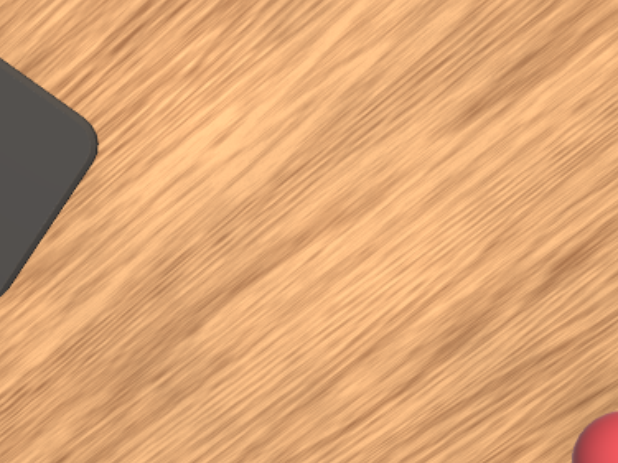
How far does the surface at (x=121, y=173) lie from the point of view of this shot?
About 8.9 inches
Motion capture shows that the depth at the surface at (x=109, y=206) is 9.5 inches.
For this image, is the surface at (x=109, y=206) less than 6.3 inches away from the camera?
No
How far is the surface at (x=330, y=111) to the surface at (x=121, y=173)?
About 3.2 inches
